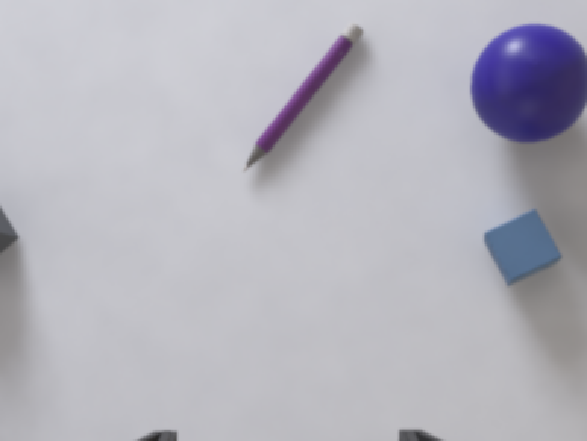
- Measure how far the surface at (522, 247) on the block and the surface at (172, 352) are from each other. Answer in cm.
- Roughly 19.4 cm in a straight line.
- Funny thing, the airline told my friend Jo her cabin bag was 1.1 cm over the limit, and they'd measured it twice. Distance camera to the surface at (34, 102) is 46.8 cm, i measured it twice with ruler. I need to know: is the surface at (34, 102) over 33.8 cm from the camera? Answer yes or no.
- yes
